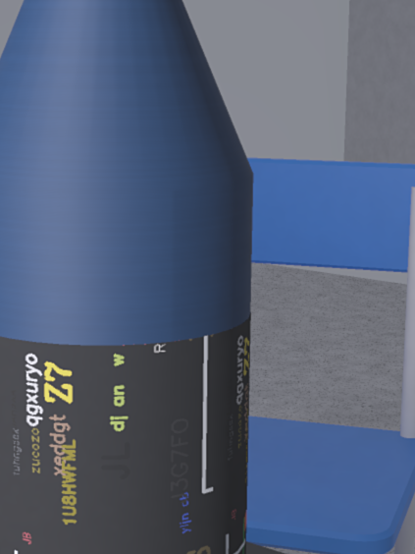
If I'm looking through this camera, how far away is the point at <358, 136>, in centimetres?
595.3 cm.
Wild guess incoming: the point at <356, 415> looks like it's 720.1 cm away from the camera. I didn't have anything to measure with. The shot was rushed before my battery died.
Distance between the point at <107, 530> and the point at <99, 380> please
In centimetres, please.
3.7 cm.
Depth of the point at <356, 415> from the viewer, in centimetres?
351.9 cm.
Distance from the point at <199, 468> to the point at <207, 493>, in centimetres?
0.8 cm.
